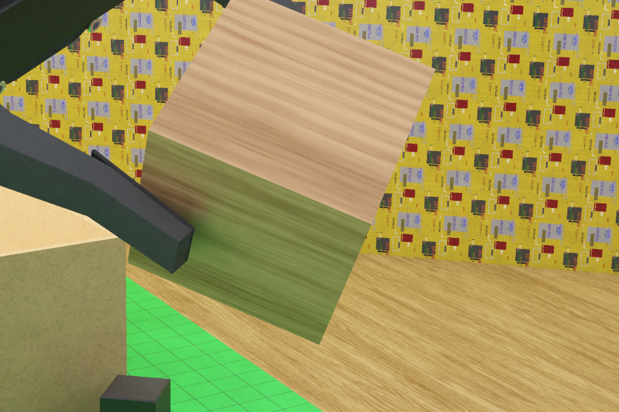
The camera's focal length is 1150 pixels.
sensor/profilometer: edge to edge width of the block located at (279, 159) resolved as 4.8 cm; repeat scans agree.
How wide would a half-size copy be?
2.4 cm
